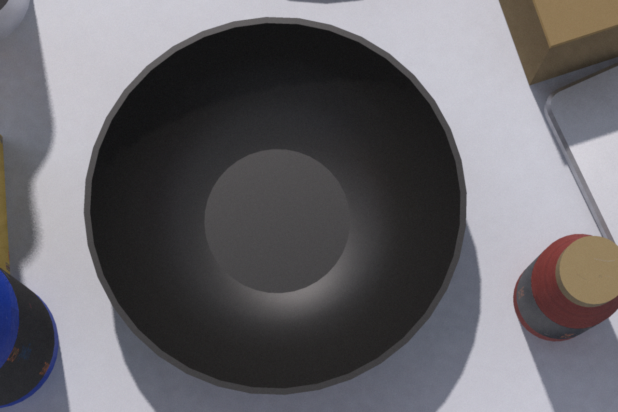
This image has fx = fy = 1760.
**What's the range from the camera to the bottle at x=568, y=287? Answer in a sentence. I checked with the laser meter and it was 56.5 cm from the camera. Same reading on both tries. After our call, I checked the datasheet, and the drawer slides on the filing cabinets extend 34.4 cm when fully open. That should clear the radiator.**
No need to estimate: it's 56.5 cm.

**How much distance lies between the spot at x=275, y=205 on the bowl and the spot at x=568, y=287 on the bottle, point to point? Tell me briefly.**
Straight line: 13.5 cm.

